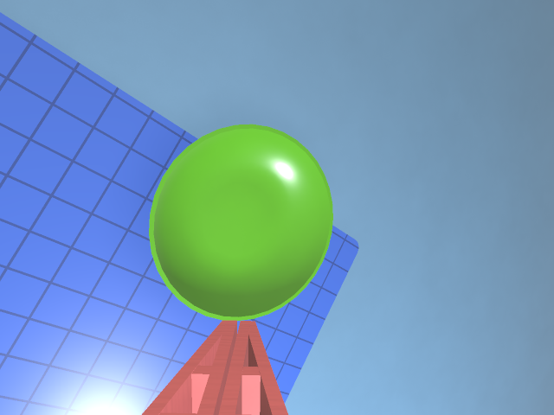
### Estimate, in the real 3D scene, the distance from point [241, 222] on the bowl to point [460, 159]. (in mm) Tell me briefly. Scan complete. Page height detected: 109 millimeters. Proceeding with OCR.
280 millimeters

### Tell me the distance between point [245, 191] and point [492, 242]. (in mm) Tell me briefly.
Approximately 357 millimeters.

